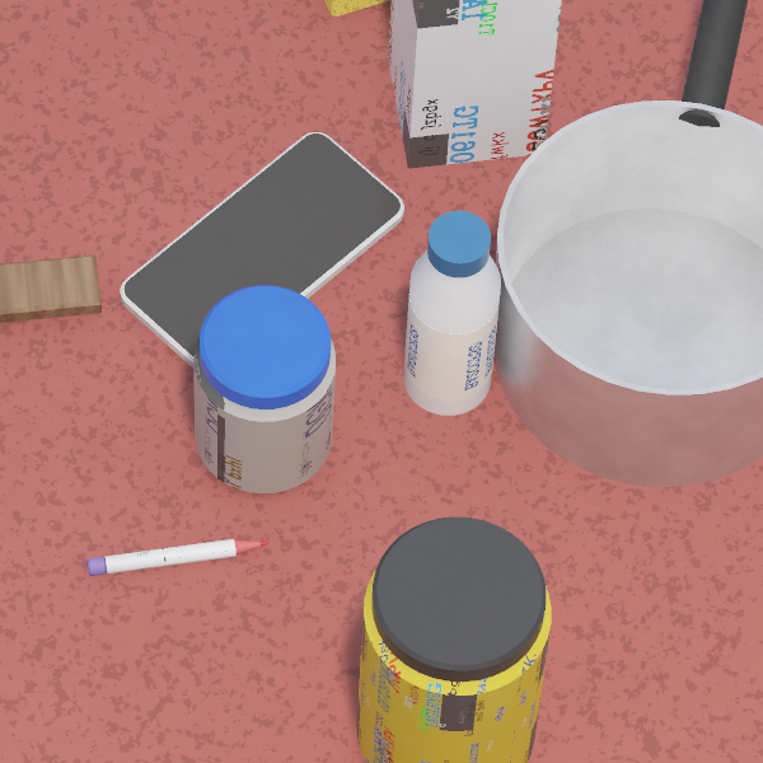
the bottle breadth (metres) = 0.04
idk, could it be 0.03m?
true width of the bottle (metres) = 0.04
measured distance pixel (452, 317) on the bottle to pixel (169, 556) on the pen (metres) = 0.18
